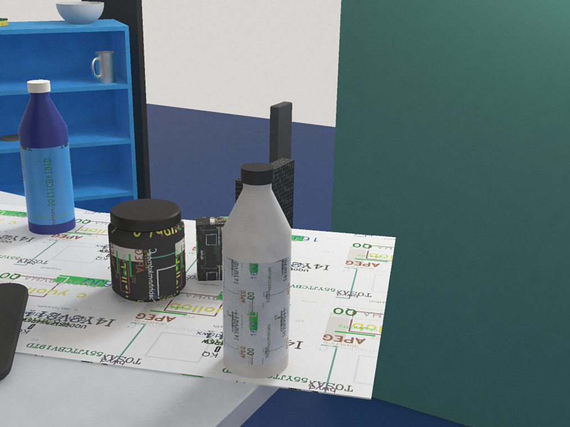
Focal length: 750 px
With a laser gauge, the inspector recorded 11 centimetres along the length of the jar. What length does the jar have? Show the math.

Physical span = 11.0 cm (as stated)
No estimate is needed, so the answer is 11.0 cm.
